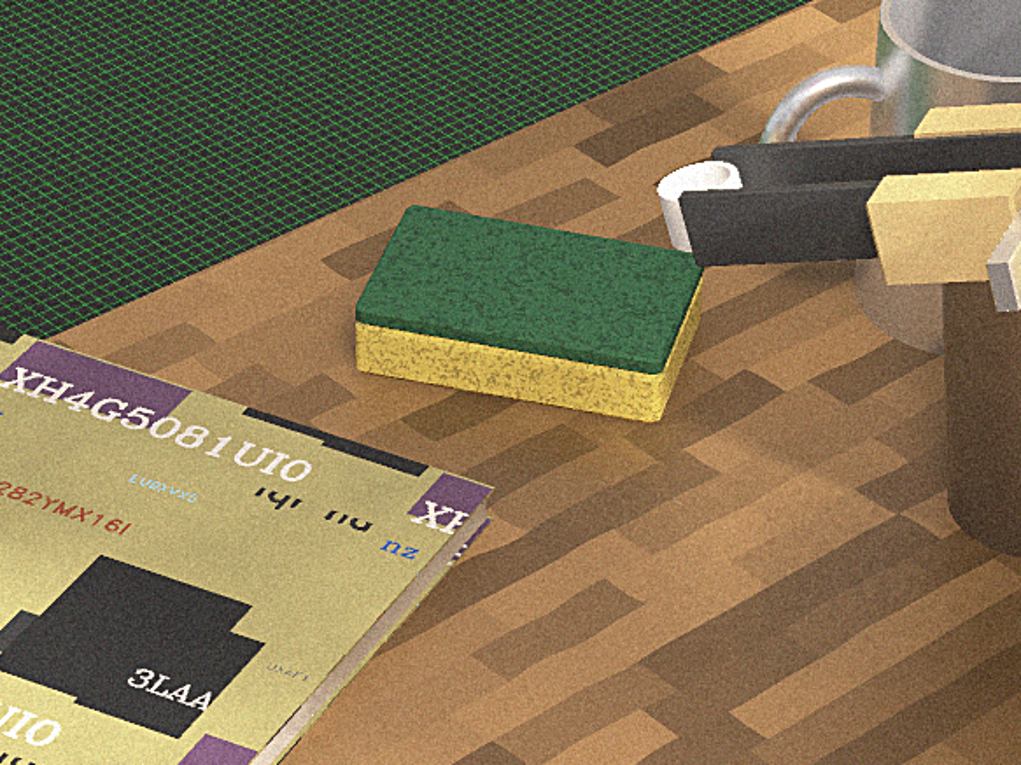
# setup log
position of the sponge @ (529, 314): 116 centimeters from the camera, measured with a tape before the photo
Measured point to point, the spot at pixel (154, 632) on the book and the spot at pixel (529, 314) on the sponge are 16 centimeters apart.
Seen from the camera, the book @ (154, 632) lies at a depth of 105 centimeters.
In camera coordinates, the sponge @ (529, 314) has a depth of 116 centimeters.
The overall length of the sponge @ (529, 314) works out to 9 centimeters.
